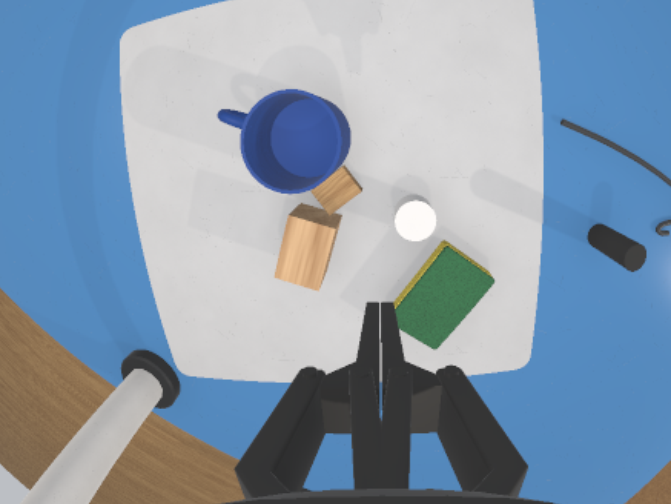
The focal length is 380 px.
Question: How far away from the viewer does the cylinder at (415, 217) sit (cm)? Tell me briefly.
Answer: Depth: 33.1 cm.

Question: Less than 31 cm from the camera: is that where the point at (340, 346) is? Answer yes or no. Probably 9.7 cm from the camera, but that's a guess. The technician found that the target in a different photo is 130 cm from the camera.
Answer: no

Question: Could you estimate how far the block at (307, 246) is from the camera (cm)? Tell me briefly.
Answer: 33.2 cm.

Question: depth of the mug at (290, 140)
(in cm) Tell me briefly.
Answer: Maybe 35.1 cm.

